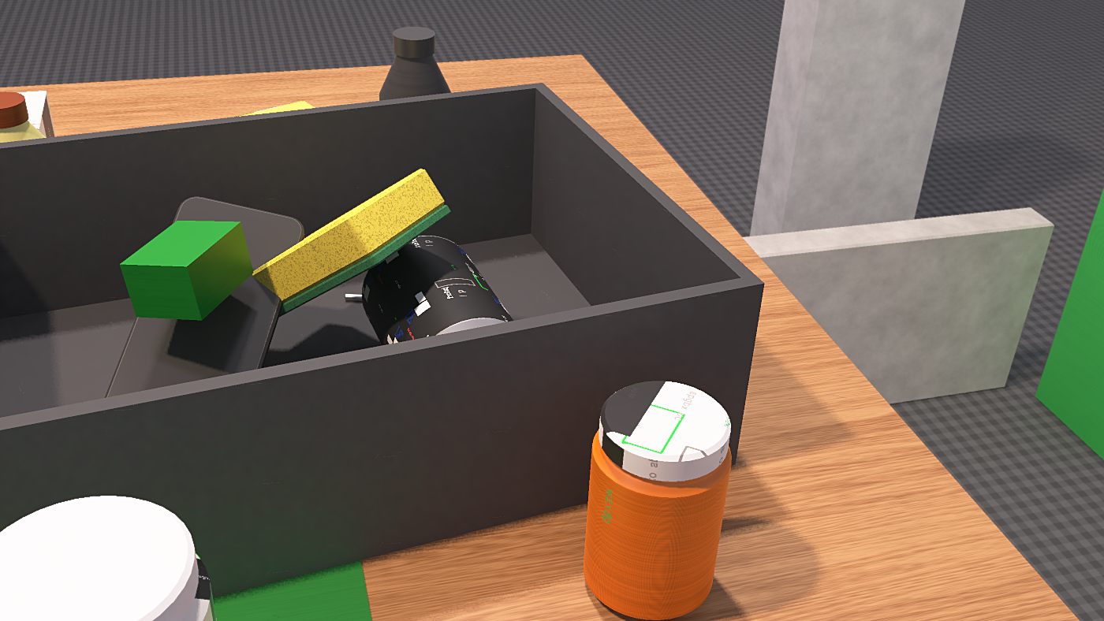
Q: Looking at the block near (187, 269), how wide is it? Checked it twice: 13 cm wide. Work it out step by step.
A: Actual size ~ 13.0 cm (your figure)
No estimate is needed, so the answer is 13.0 cm.
